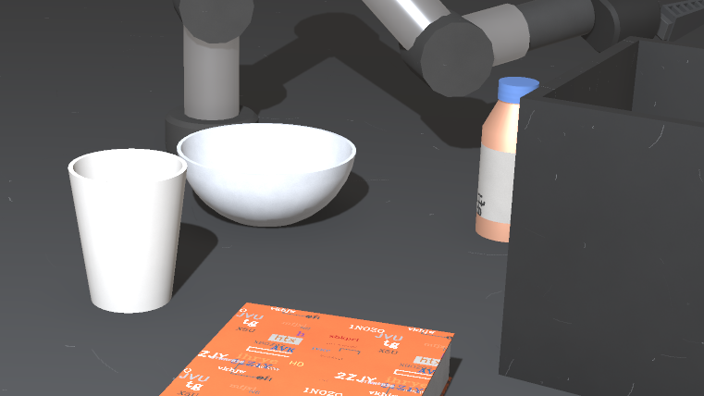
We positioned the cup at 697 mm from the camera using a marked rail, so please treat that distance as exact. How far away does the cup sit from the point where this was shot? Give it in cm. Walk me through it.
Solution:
Depth ≈ 69.7 cm (given)
There's nothing to calculate: the depth is 69.7 cm.
